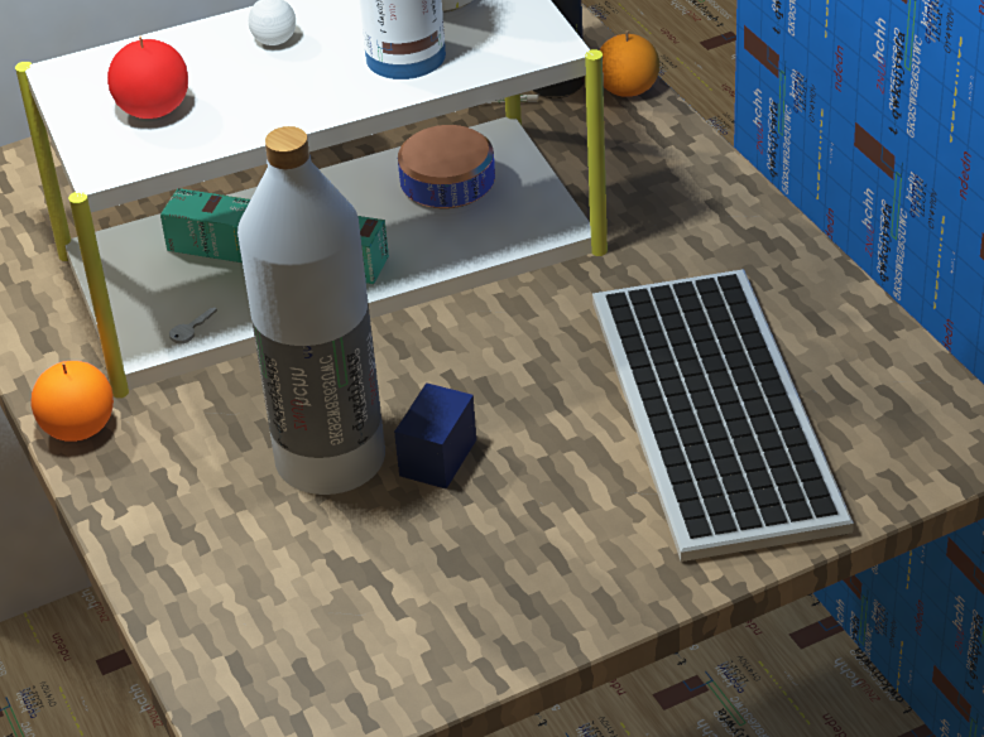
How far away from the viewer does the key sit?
1.87 m.

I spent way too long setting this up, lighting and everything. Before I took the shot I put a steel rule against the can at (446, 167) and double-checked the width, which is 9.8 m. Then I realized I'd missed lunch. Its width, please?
Roughly 0.08 m. The 9.8 m figure must have the wrong number or unit.

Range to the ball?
1.83 m.

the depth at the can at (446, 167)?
1.96 m.

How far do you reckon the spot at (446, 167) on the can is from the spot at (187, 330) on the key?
0.27 m.

